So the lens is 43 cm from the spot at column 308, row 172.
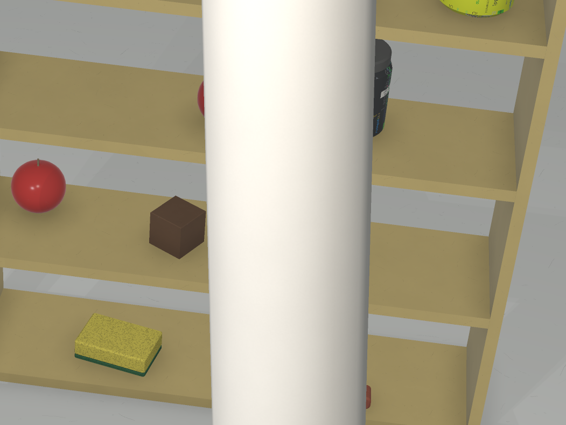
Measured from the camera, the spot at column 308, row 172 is 43 cm away.
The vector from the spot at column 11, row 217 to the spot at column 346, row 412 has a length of 104.6 cm.
